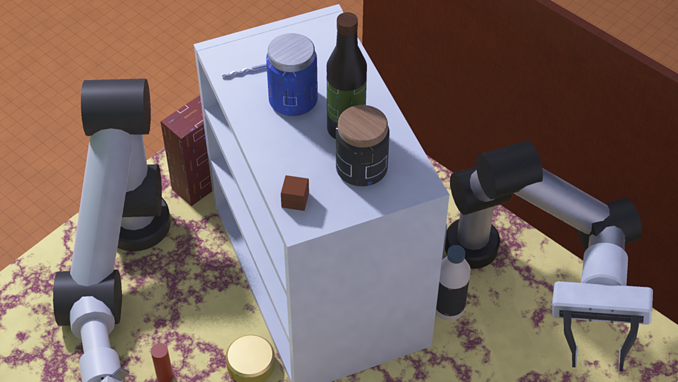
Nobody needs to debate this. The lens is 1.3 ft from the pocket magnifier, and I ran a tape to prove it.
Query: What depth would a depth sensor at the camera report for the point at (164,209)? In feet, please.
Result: 7.6 ft
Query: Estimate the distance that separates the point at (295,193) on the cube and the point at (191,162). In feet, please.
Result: 1.8 ft
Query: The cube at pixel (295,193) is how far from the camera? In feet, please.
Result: 5.9 ft
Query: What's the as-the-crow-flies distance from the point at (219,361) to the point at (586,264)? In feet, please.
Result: 2.2 ft
